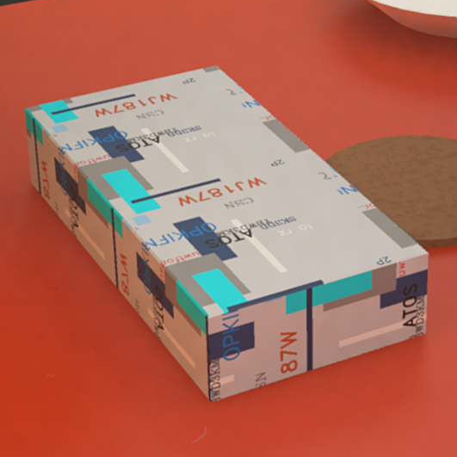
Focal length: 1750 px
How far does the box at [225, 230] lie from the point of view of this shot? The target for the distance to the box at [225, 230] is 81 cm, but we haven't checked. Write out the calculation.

Actual size: about 9.6 cm
Edge pixels: (128, 300), (311, 150)
Size in the image = sqrt((311 - 128)^2 + (300 - 150)^2) = 237 px
Distance = focal length * actual size / size in the image = 1750 * 9.6 / 237 = 70.9 cm
